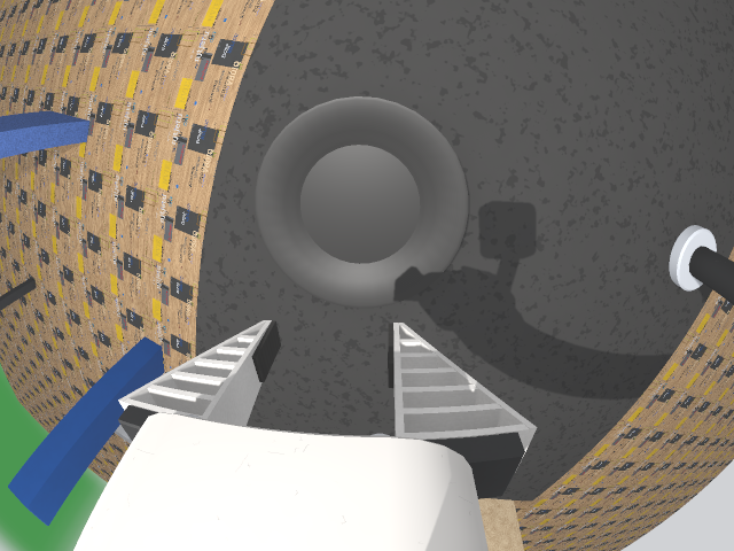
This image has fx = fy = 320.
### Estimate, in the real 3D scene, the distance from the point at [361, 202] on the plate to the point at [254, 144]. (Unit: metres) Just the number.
0.132

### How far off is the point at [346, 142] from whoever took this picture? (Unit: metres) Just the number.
0.289

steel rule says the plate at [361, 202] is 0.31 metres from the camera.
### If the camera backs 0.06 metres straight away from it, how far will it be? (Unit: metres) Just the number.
0.37

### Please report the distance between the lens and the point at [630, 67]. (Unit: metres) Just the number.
0.208

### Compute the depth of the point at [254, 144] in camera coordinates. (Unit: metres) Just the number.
0.303

